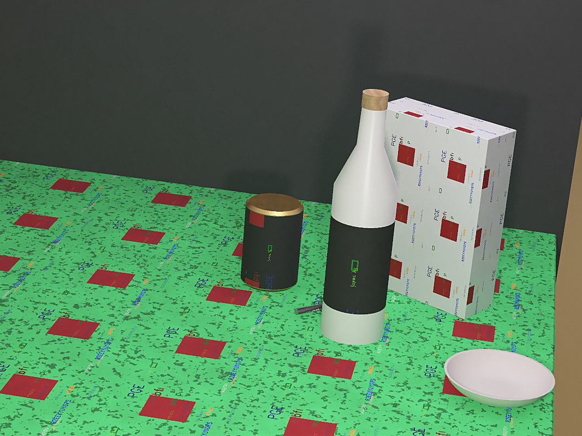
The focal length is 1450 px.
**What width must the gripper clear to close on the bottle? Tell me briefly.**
roughly 0.07 m

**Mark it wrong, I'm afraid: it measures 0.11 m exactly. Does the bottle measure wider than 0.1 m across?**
yep

